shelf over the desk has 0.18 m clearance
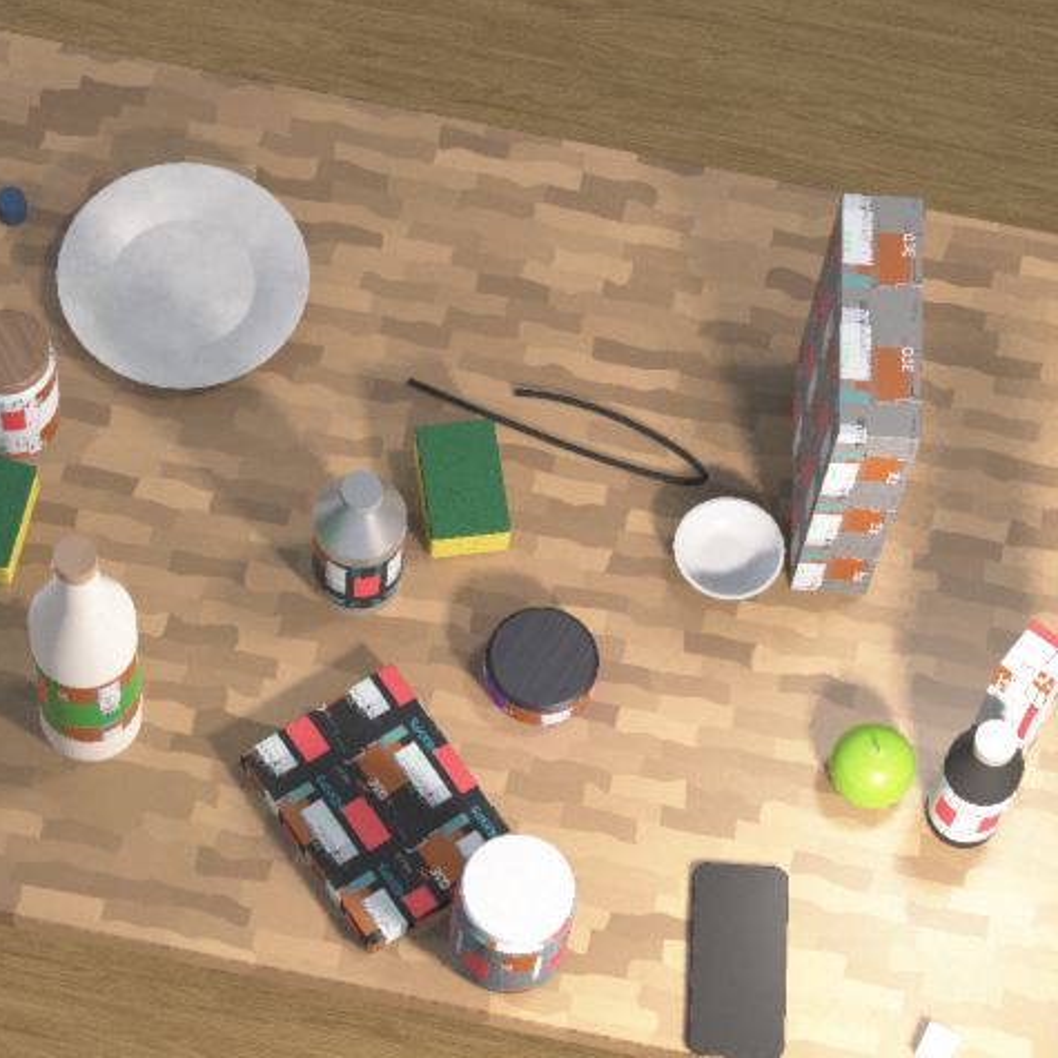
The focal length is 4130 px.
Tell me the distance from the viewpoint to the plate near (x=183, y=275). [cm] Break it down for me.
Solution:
Actual size ≈ 19.6 cm
Endpoints: (56, 275), (308, 275)
Size in the image = 308 - 56 = 252 px
Depth = focal length · actual size / size in the image = 4130 · 19.6 / 252 = 321.2 cm
